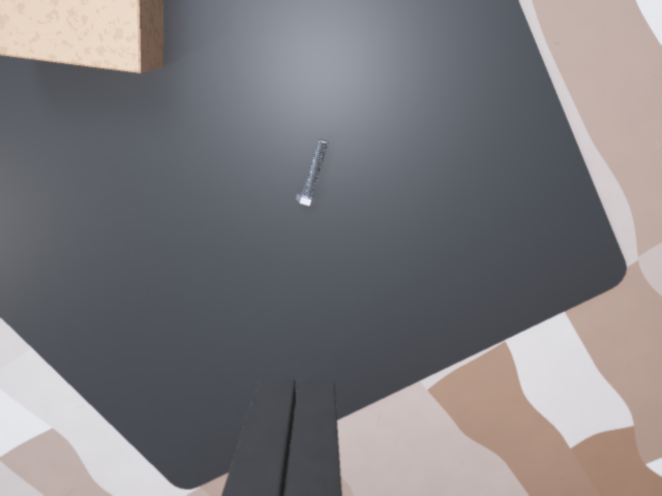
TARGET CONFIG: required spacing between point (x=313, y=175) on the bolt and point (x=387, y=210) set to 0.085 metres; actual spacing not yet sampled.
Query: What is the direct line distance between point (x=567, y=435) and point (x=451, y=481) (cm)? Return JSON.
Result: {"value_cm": 9.2}
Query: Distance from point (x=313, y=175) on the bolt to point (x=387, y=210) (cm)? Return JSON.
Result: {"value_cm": 4.9}
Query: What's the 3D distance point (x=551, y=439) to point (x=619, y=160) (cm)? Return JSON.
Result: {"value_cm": 20.9}
